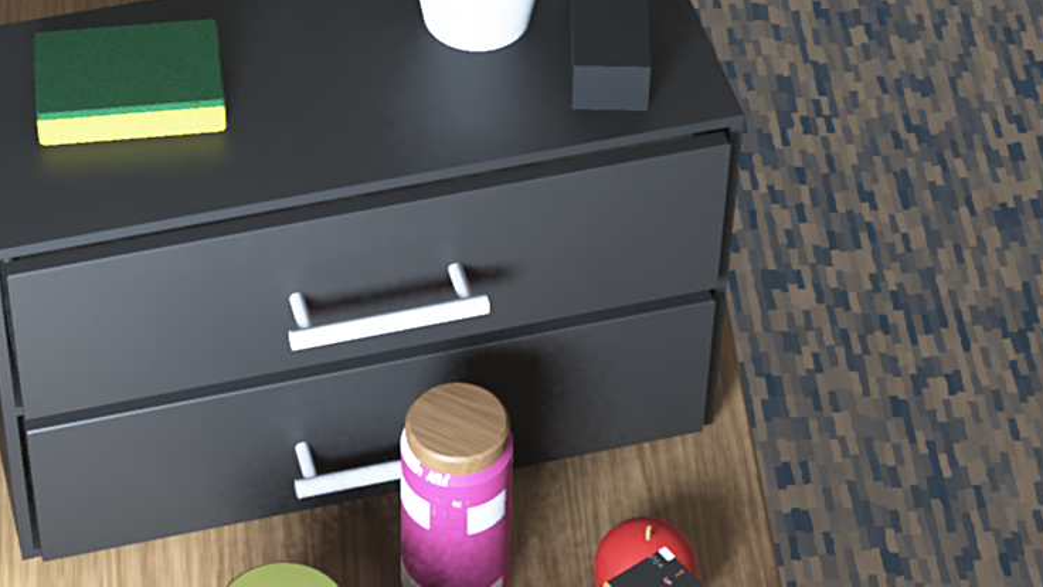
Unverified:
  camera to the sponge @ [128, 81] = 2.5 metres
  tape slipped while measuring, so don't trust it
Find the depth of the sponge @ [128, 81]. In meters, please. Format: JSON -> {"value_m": 1.8}
